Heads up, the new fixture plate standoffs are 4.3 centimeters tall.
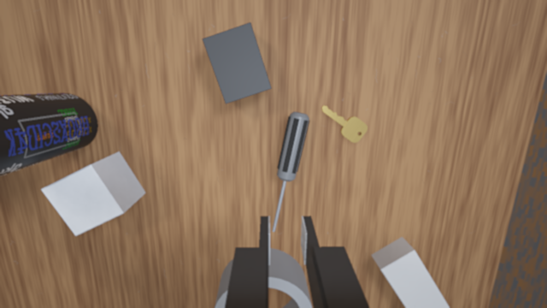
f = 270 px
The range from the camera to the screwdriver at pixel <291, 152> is 25.9 centimeters.
